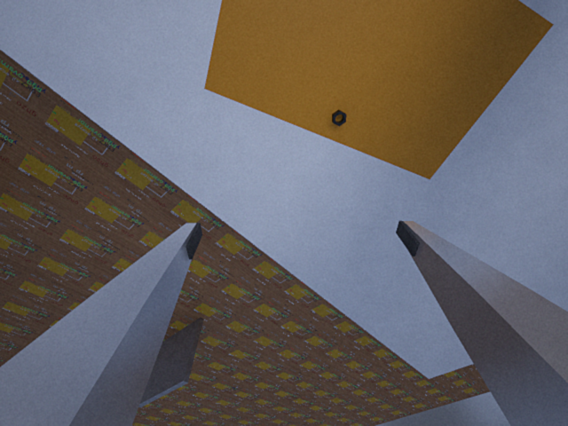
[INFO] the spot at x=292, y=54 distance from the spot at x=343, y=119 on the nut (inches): 4.4
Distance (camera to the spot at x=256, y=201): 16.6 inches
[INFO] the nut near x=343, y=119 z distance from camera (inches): 13.5
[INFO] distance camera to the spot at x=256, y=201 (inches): 16.6
